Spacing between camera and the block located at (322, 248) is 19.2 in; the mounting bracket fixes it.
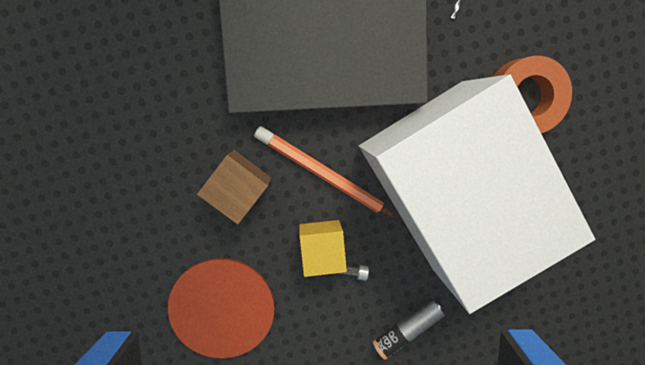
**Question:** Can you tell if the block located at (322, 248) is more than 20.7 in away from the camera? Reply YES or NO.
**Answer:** NO

